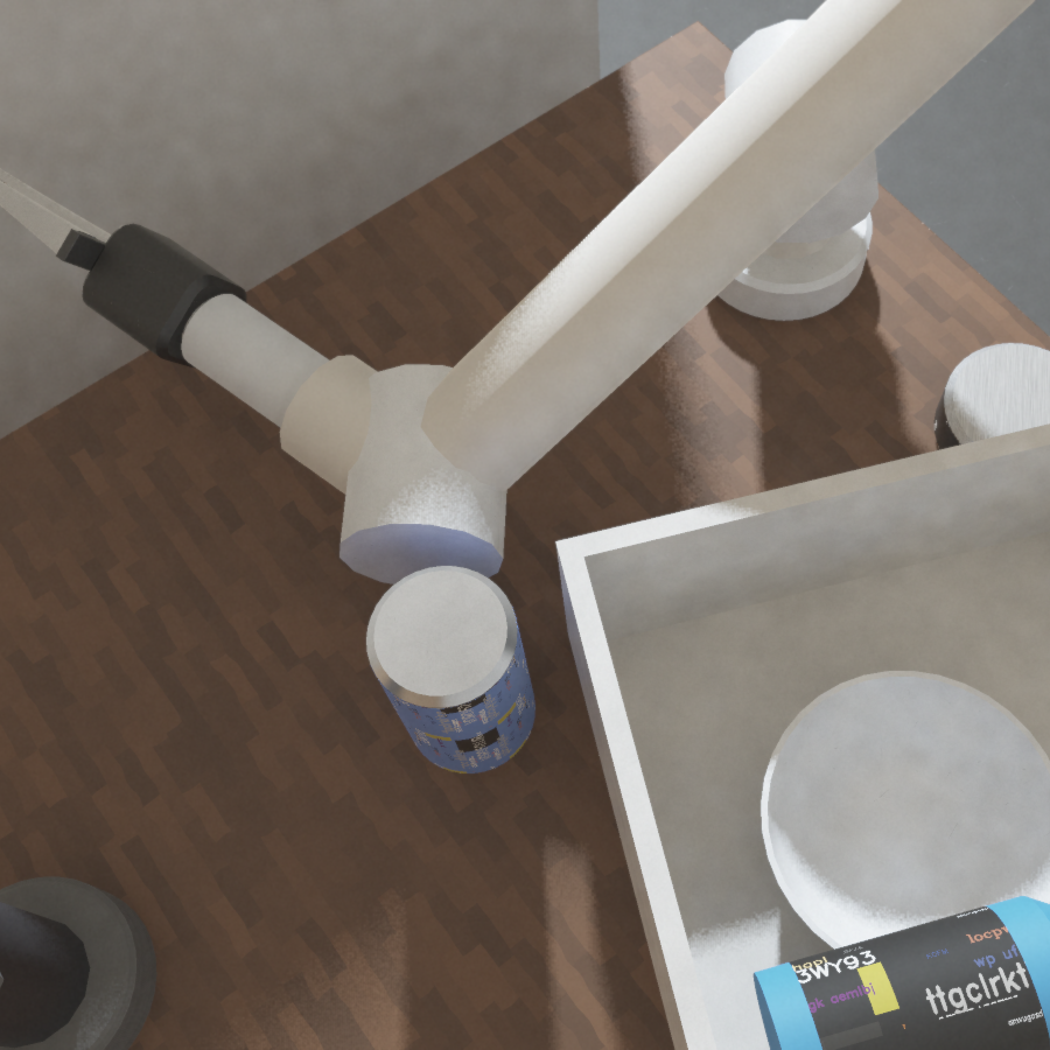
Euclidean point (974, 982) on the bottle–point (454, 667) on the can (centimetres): 24.6
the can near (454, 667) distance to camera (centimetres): 54.5
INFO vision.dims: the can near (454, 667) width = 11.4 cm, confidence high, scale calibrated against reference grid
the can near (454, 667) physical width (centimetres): 11.4
